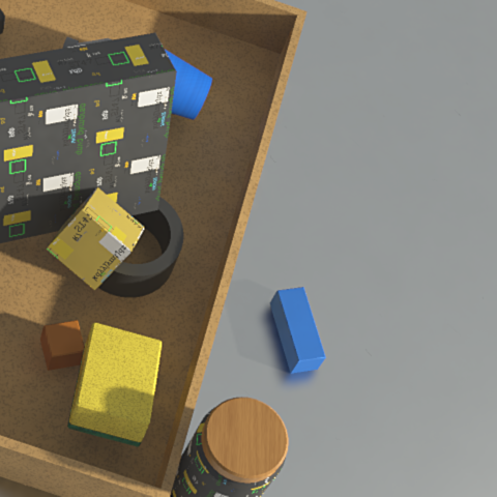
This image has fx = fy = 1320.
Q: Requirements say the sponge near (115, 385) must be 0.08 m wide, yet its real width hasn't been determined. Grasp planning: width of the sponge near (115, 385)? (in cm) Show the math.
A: Depth: about 119.8 cm
Endpoints: (77, 376), (153, 392)
Size in the image = sqrt((153 - 77)^2 + (392 - 376)^2) = 78 px
True size = depth * size in the image / focal length = 119.8 * 78 / 1320 = 7.1 cm
